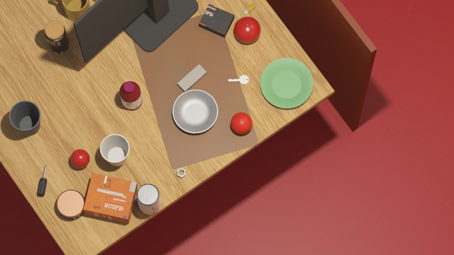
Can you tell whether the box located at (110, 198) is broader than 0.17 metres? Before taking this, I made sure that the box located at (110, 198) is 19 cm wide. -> Yes
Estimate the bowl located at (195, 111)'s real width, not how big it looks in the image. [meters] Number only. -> 0.18
